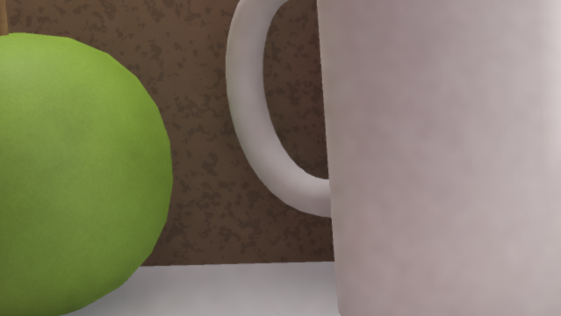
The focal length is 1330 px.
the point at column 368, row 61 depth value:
29.7 cm.
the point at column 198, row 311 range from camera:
34 cm.
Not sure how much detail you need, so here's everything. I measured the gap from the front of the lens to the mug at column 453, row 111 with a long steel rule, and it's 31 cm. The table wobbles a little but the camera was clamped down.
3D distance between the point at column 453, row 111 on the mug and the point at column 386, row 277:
4.6 cm.
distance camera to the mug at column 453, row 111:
31 cm.
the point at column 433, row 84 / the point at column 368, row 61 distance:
1.8 cm.
